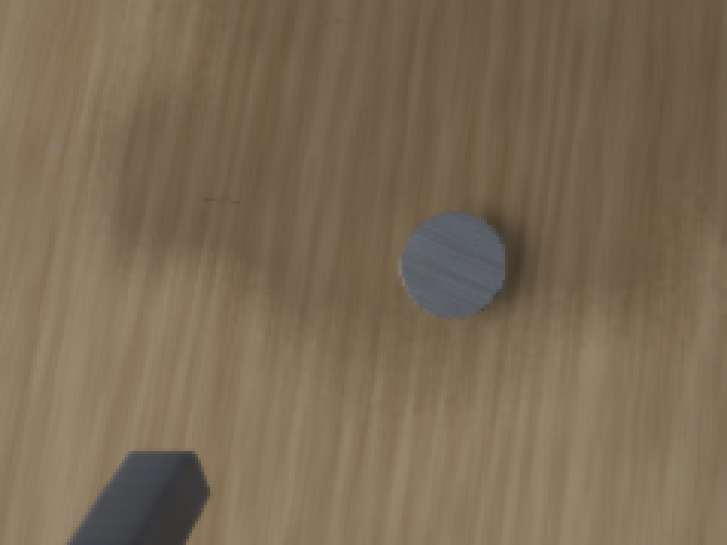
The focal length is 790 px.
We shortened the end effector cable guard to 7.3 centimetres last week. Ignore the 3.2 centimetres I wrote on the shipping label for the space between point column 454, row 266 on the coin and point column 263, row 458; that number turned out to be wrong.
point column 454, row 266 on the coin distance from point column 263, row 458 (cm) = 4.5
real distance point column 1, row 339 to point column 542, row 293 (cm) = 9.4
